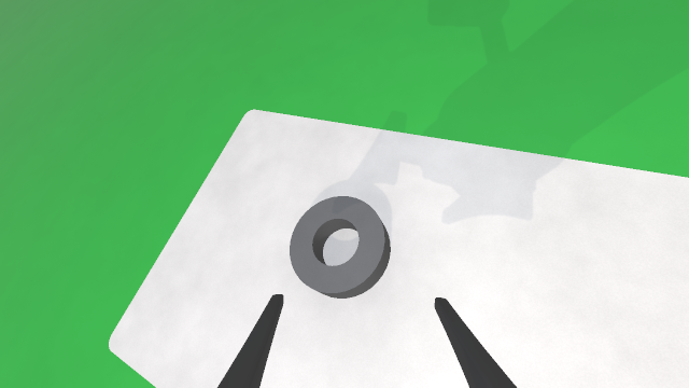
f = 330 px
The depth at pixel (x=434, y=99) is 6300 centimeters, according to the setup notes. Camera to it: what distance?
6300 centimeters can't be right. It looks like about 26.1 centimeters.
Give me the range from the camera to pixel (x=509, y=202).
It's roughly 20.6 centimeters from the lens.
